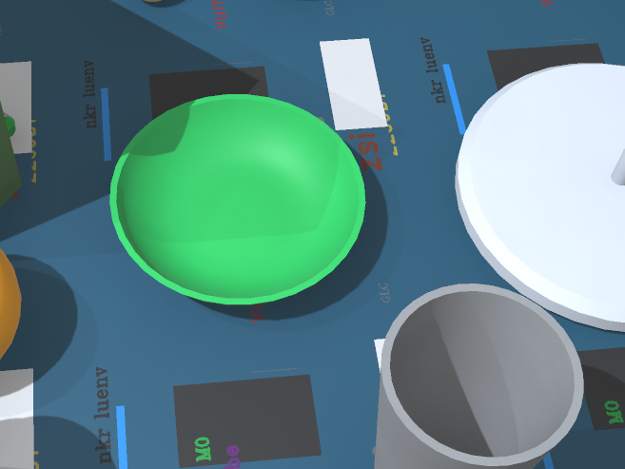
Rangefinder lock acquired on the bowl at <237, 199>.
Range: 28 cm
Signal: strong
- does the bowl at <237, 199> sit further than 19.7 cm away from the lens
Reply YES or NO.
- YES
